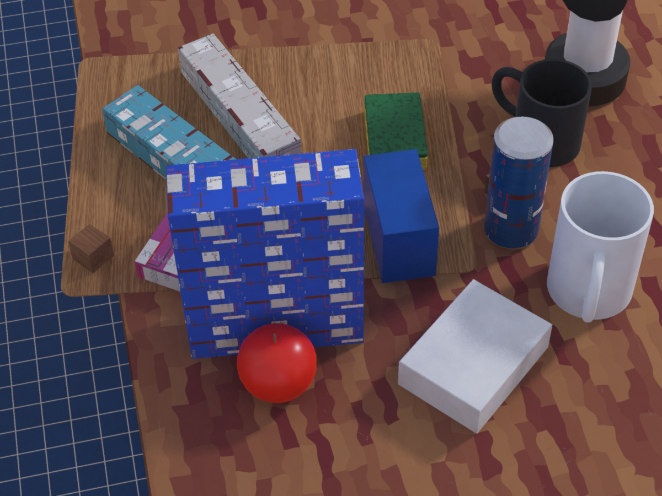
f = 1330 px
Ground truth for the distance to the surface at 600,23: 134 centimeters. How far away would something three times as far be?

402 centimeters

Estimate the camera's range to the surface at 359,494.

Around 112 centimeters

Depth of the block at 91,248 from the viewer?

Around 126 centimeters

